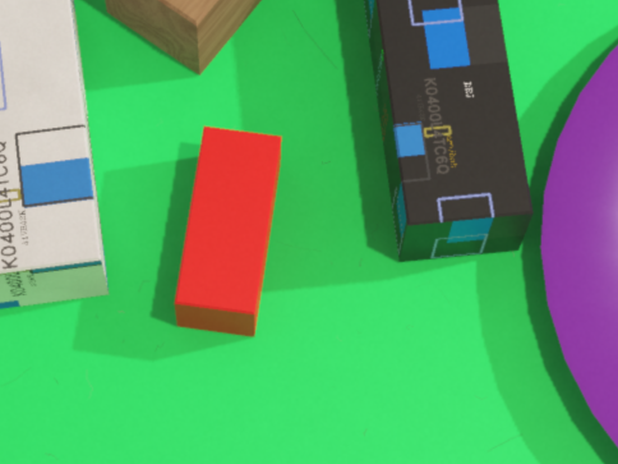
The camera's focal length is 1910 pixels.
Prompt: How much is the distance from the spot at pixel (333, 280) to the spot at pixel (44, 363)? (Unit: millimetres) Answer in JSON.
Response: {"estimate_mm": 106}

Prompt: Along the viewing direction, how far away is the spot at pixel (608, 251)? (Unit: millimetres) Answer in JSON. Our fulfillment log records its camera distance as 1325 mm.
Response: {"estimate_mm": 1325}

